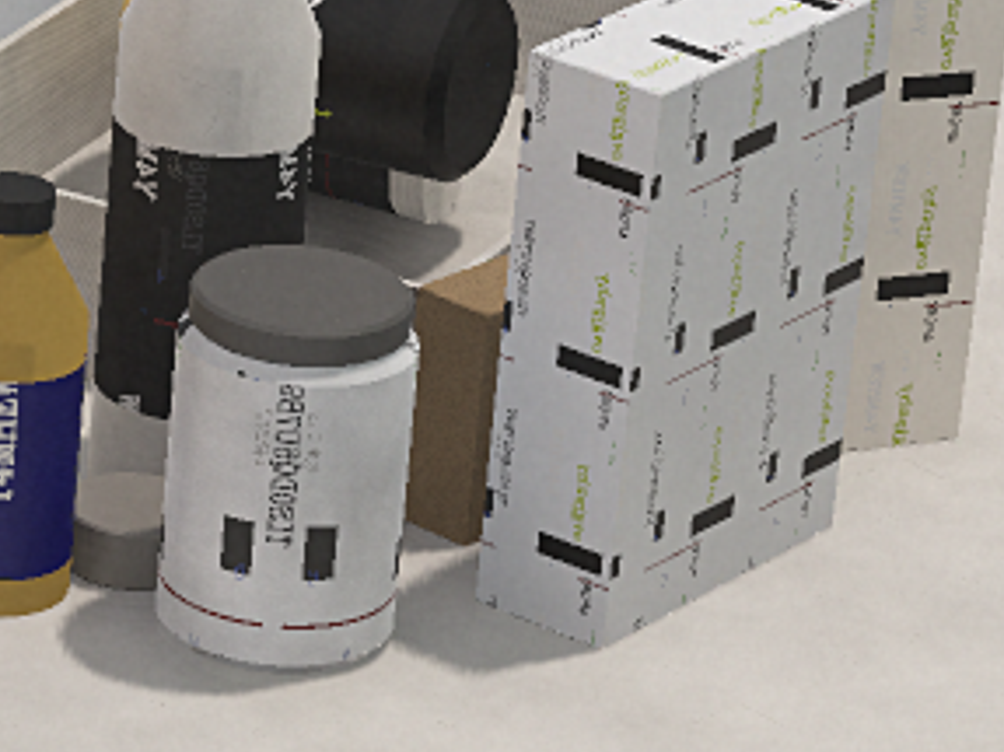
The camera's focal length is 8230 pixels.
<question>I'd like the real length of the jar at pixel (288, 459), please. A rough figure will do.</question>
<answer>16 cm</answer>
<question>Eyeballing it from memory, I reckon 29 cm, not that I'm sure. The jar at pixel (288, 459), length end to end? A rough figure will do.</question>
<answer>16 cm</answer>
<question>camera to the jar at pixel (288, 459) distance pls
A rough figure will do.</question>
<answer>300 cm</answer>
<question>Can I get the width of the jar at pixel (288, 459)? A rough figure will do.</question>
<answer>9 cm</answer>
